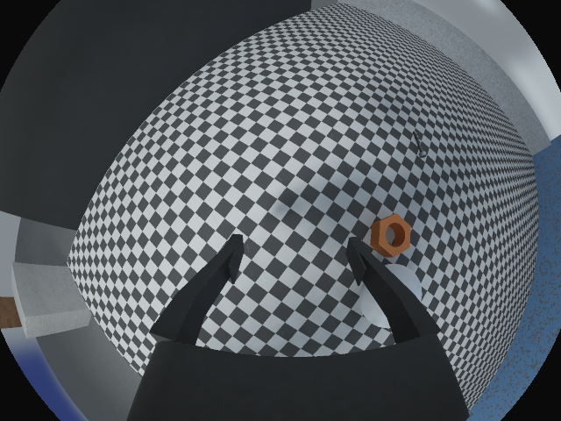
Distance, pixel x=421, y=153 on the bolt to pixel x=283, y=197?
19.3 centimetres

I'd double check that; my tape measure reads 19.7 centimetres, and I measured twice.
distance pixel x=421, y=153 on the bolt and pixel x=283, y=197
19.7 centimetres

